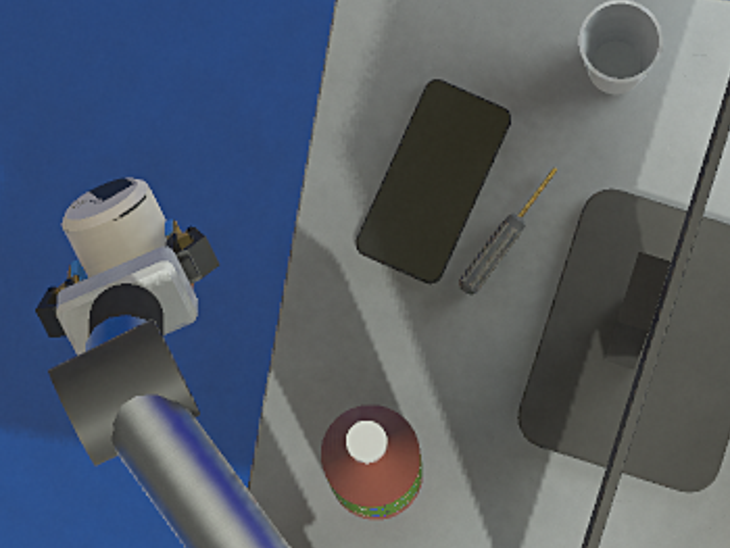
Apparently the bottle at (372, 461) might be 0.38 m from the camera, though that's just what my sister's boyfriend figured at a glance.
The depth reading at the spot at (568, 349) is 3.21 m.
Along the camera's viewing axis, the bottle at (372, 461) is 2.92 m out.
